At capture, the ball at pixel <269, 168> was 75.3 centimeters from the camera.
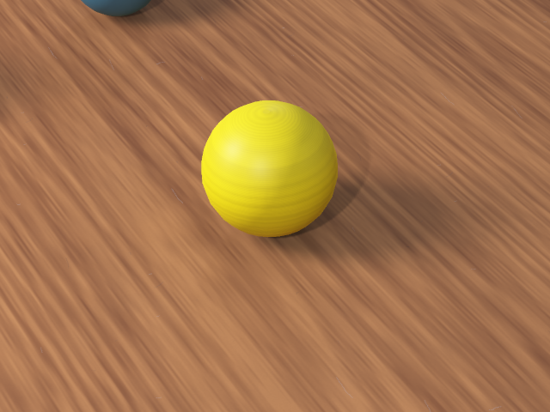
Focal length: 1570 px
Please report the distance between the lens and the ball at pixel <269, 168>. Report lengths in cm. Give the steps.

Distance from the camera = 75.3 cm (as stated)
No estimate is needed, so the answer is 75.3 cm.
